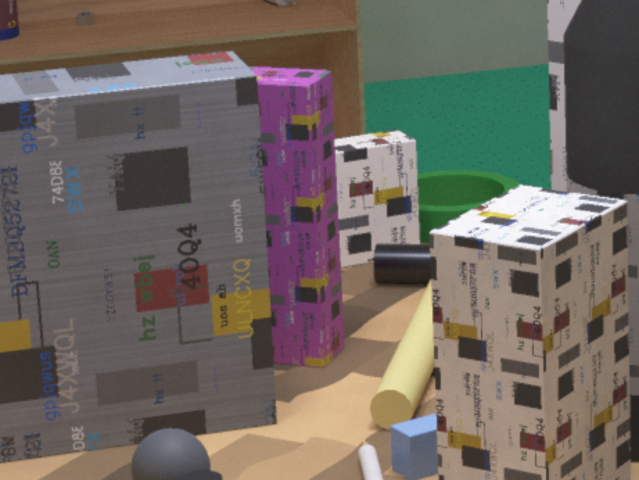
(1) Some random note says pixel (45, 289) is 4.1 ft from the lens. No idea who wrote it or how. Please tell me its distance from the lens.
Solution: 5.1 ft
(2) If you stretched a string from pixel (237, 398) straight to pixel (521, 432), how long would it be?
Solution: 0.8 ft
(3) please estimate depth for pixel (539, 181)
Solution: 14.9 ft
